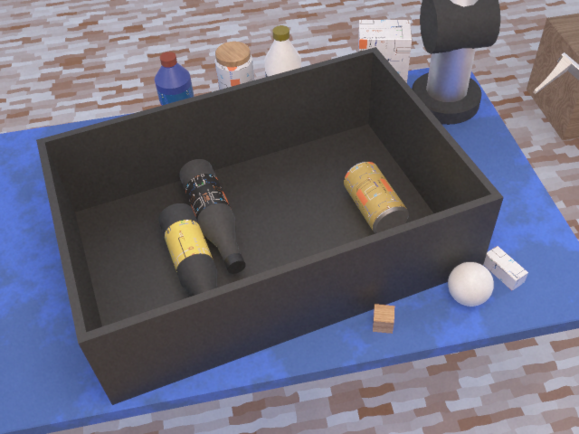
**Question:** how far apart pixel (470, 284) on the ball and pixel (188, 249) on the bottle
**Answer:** 43 centimetres

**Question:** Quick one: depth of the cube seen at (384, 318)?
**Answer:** 96.5 centimetres

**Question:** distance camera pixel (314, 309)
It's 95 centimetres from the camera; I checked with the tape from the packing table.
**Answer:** 95 centimetres

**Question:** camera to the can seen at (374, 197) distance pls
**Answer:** 107.9 centimetres

